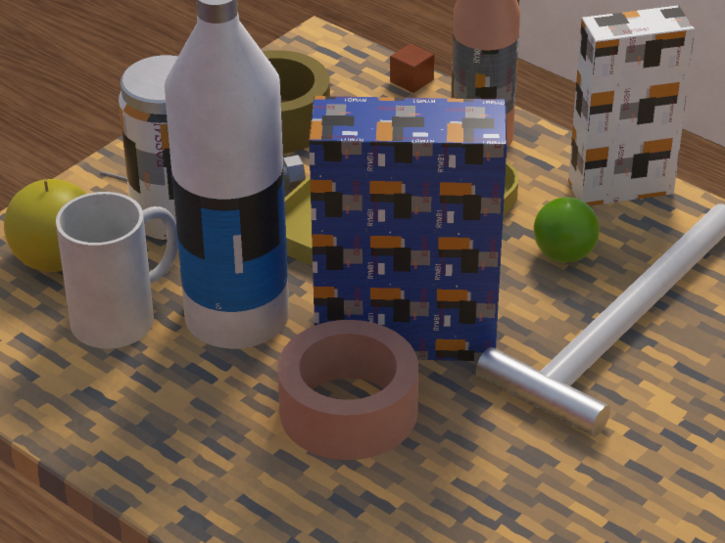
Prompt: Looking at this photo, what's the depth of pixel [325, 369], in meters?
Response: 1.49

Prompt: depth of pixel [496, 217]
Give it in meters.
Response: 1.42

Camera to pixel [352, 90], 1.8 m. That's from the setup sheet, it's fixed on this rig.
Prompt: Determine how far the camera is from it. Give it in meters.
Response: 1.8

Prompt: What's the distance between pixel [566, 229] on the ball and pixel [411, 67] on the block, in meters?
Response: 0.3

